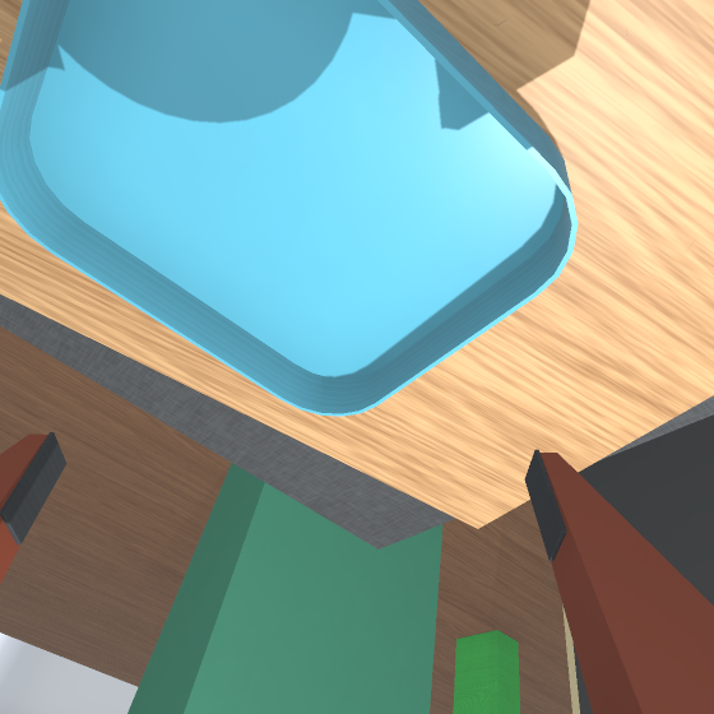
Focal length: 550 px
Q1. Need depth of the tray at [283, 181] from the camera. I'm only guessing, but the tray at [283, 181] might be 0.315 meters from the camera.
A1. 0.23 meters

